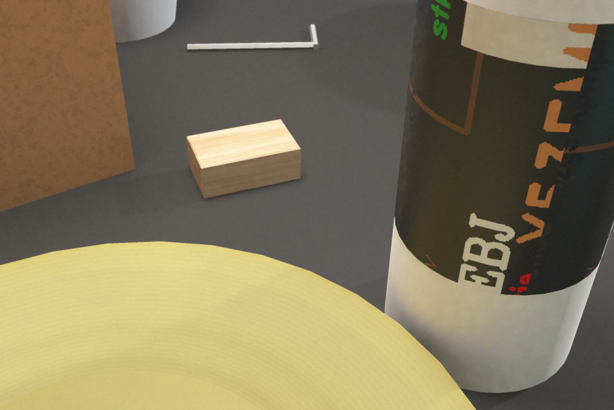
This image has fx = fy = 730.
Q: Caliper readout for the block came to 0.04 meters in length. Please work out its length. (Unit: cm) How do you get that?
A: True size: about 4.0 cm (your figure)
So the length is 4.0 cm.
